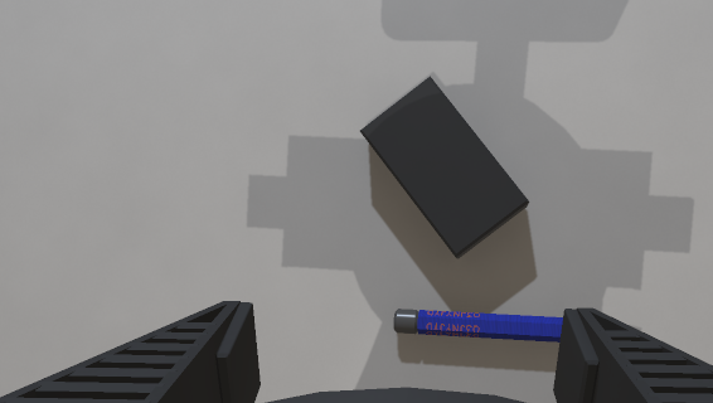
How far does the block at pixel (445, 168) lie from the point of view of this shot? 8.6 inches.
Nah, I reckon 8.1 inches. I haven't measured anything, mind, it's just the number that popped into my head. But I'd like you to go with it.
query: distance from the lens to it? 8.6 inches.
